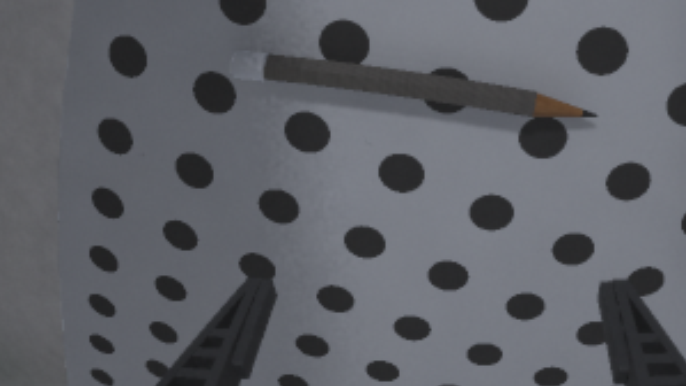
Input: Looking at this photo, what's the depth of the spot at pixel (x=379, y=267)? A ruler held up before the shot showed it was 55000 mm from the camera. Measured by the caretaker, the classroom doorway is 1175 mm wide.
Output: That 55000 mm doesn't fit this picture. I'd estimate 268 mm.
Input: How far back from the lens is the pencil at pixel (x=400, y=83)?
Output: 203 mm
